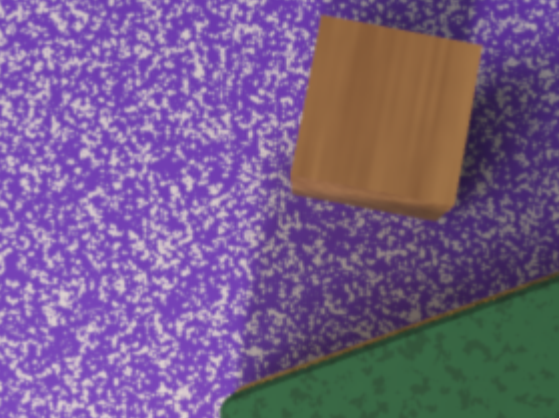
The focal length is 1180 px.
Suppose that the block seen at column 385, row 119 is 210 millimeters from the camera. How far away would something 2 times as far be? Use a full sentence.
That would be 420 millimeters.

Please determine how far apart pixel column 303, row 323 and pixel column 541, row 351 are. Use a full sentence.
A string stretched from pixel column 303, row 323 to pixel column 541, row 351 would measure 56 millimeters.

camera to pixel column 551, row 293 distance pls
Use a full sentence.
Measured from the camera, pixel column 551, row 293 is 197 millimeters away.

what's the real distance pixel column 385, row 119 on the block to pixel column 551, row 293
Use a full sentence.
A string stretched from pixel column 385, row 119 on the block to pixel column 551, row 293 would measure 43 millimeters.

